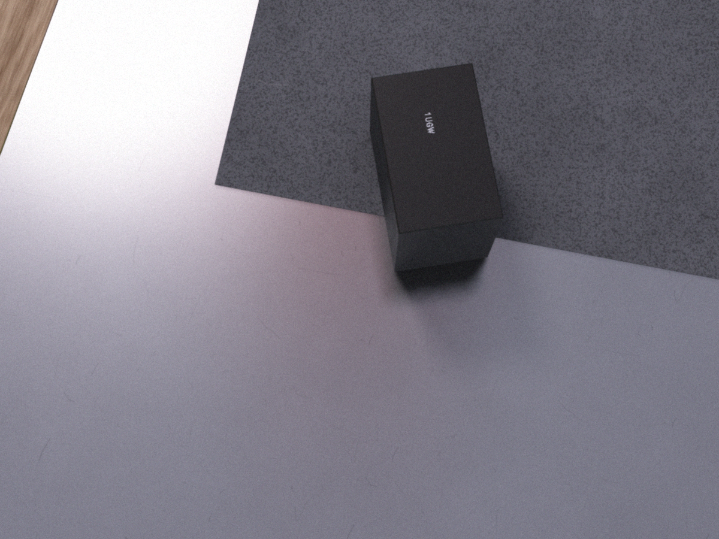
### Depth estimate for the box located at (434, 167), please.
671 millimeters

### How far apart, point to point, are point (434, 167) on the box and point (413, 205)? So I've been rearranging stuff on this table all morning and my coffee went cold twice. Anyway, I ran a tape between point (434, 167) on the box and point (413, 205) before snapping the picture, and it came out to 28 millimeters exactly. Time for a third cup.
28 millimeters

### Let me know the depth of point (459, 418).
788 millimeters

